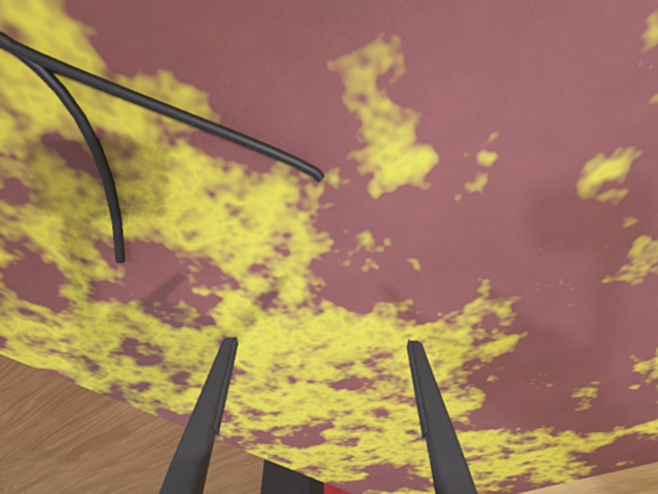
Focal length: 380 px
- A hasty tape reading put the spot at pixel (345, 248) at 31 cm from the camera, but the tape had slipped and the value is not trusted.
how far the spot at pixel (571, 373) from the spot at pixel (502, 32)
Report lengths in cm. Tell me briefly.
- Roughly 31.9 centimeters.
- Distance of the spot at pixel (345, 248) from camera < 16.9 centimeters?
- No.
